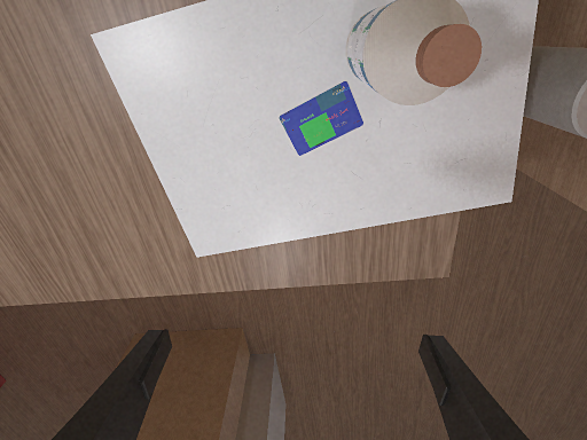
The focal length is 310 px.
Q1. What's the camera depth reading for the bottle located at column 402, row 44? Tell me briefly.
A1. Looks like 19 cm.

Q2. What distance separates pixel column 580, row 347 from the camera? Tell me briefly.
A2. Somewhere near 161 cm.

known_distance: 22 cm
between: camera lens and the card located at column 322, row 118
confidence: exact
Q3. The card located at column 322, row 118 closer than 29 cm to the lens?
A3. Yes

